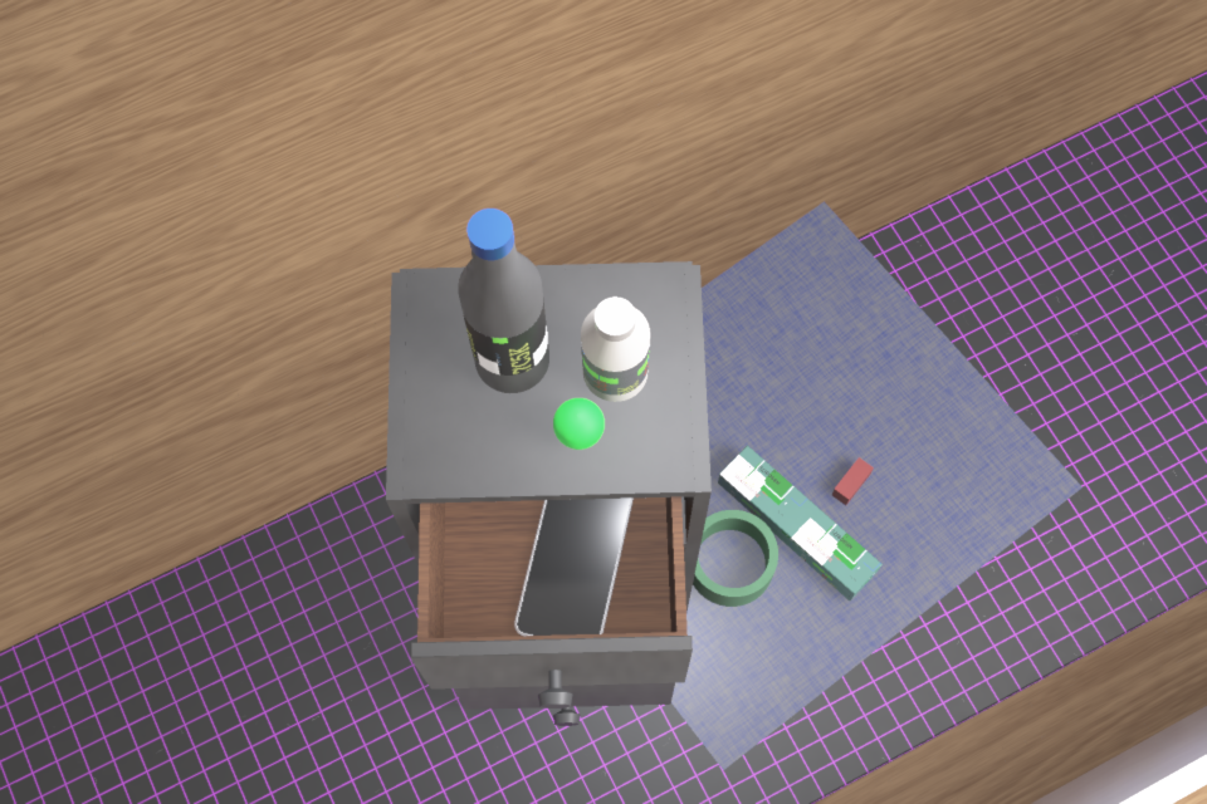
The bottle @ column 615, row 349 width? 1.9 in or so.
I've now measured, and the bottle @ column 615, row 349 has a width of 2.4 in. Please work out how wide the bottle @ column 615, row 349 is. The stated value is 2.4 in.
